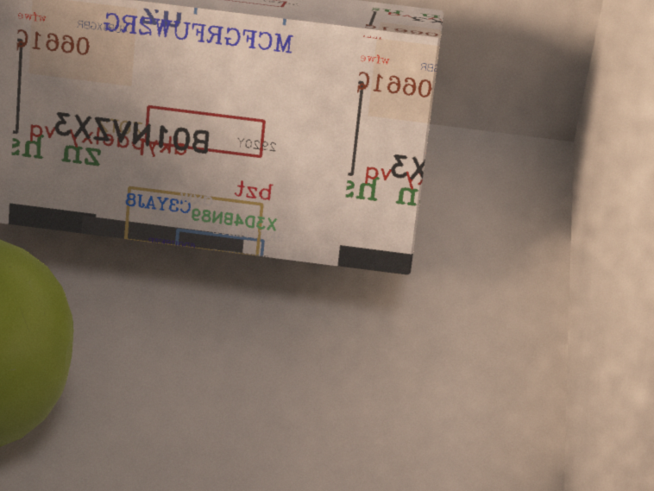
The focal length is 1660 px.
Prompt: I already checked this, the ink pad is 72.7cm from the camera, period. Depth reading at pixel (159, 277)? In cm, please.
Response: 63.4

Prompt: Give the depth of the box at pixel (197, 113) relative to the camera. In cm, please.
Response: 59.3

